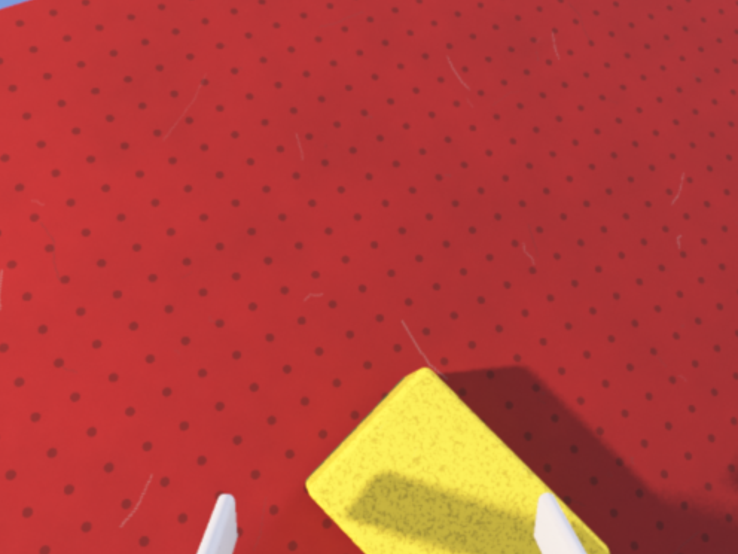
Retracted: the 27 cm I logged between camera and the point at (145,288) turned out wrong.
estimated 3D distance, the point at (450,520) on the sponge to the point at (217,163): 18.4 cm
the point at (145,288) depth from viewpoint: 22.4 cm
